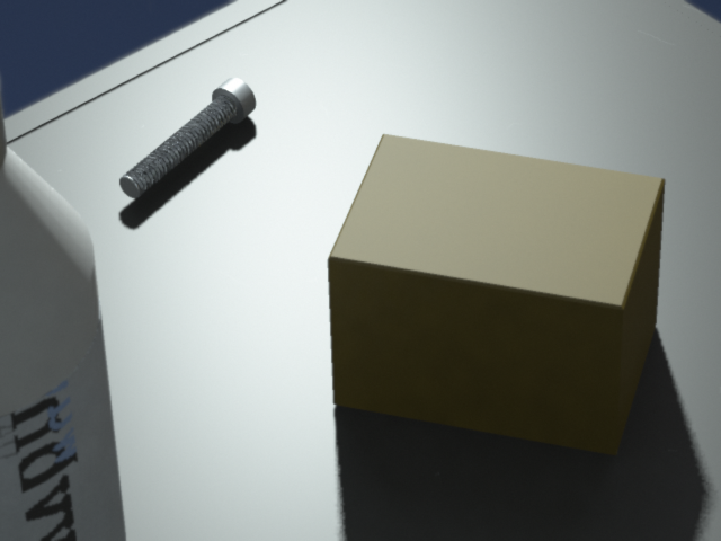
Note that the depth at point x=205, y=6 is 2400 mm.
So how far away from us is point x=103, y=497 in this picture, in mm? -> 375
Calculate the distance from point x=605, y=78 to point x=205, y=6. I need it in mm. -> 1931
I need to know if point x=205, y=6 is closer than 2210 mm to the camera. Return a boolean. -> false
